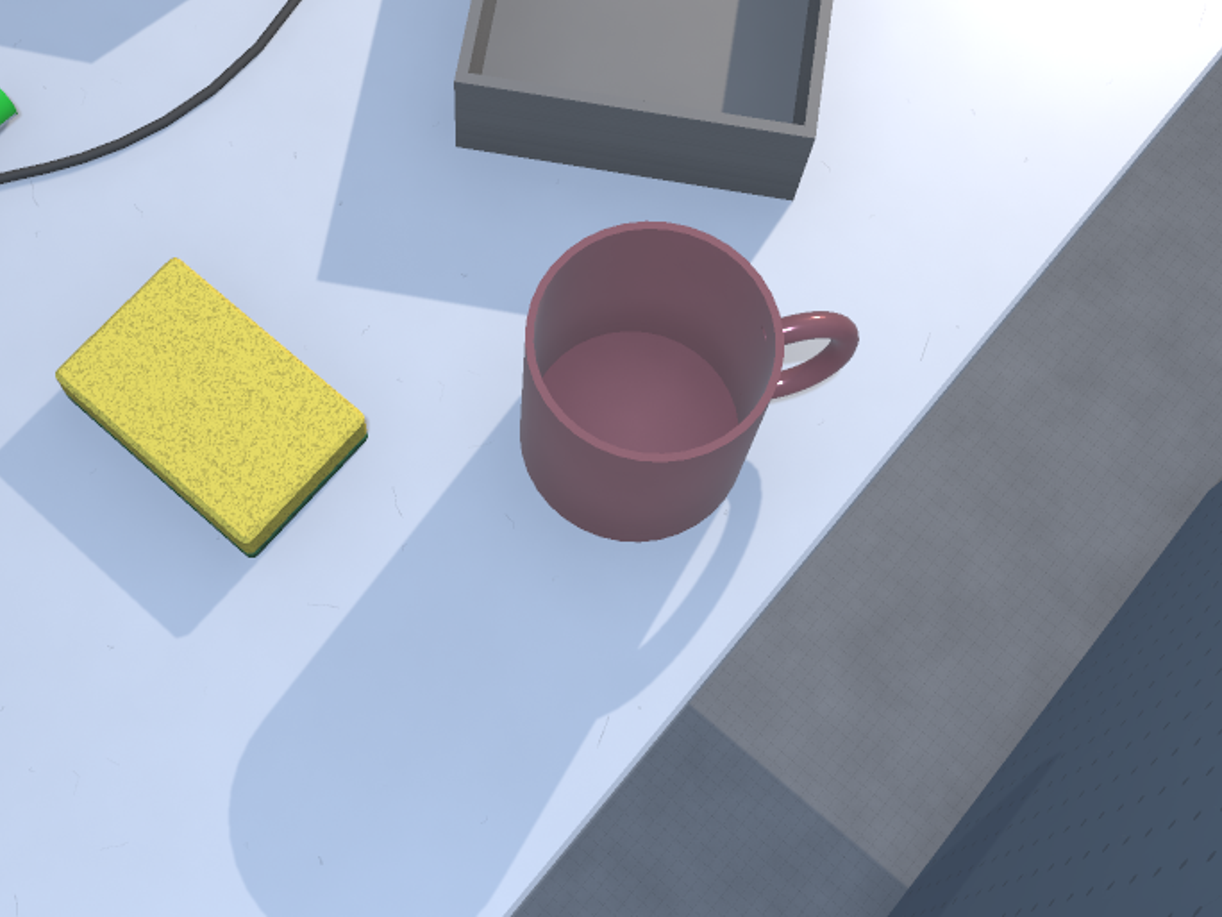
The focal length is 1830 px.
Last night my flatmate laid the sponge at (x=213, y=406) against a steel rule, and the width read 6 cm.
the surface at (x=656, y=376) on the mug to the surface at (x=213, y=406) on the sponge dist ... 15 cm
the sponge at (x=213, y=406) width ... 6 cm
